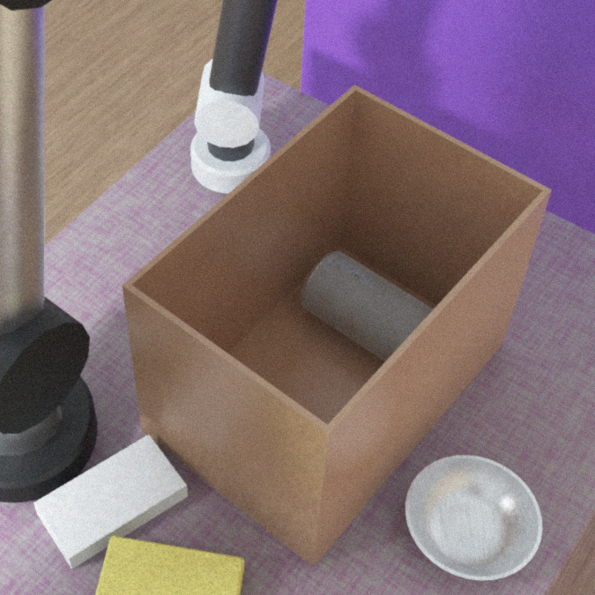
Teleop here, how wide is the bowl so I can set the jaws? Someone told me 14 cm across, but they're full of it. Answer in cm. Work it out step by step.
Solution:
Depth ≈ 91.9 cm
Edge pixels: (406, 517), (541, 517)
Apparent size = 541 - 406 = 135 px
Focal length ≈ 1090 px
Actual size = depth * apparent size / focal length = 91.9 * 135 / 1090 = 11.4 cm
